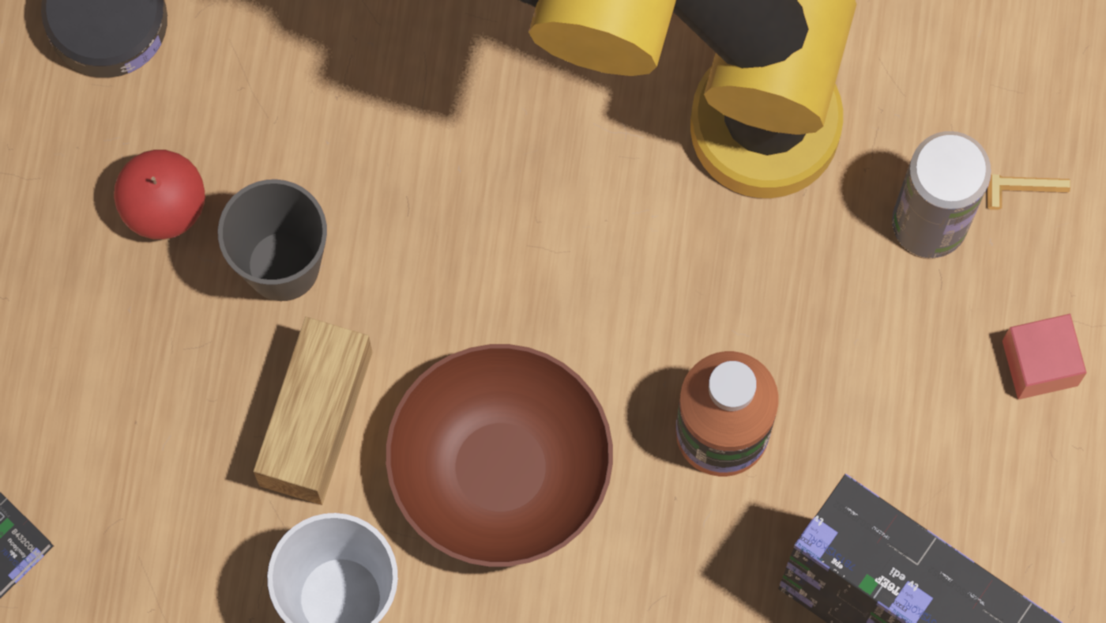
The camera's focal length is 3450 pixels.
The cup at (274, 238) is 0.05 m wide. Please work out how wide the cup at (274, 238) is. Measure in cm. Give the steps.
Real size = 5.0 cm (from the question)
So the width is 5.0 cm.
